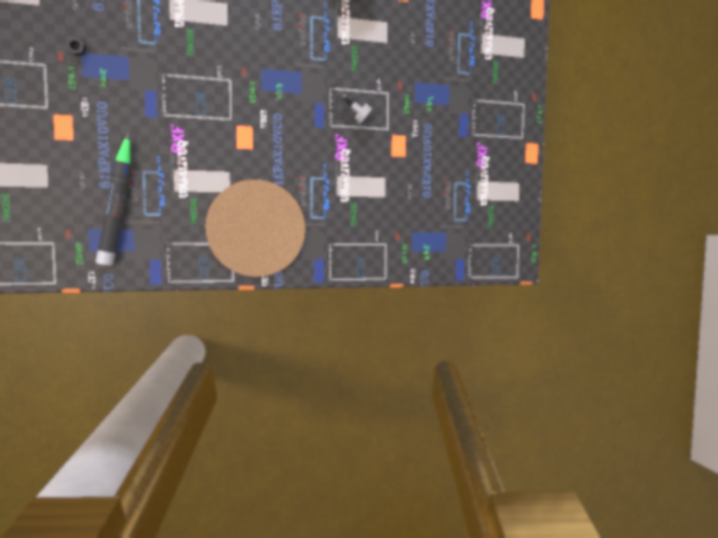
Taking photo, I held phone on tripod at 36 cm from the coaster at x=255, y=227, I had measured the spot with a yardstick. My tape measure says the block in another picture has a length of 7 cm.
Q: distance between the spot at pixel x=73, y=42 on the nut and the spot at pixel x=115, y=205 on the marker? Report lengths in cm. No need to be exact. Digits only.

13

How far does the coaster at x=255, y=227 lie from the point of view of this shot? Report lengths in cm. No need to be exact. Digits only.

36

